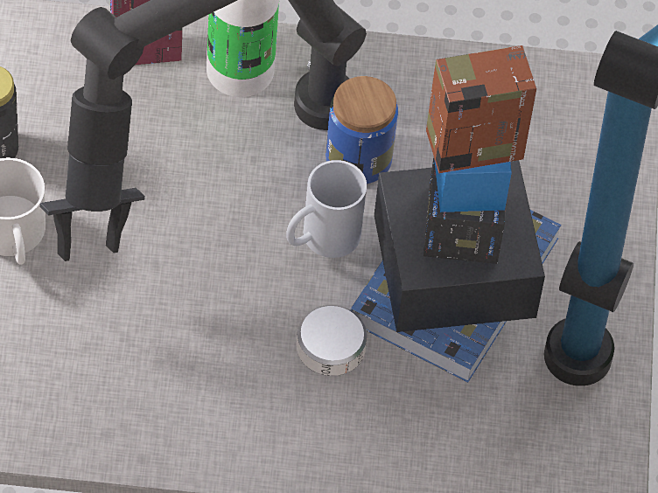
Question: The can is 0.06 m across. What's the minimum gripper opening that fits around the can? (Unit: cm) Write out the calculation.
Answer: Physical size = 6.0 cm (your figure)
No estimate is needed, so the answer is 6.0 cm.
